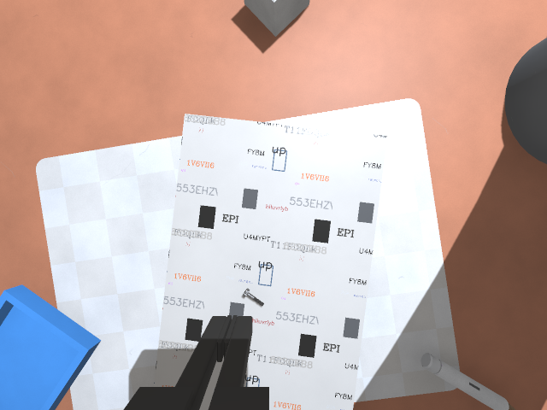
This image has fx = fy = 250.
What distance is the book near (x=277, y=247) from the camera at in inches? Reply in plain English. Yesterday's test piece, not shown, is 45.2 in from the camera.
About 8.2 in.
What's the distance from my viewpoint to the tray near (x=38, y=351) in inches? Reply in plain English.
It's 8.9 in away.
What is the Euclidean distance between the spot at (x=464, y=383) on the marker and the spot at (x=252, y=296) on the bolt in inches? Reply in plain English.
They're about 7.2 in apart.
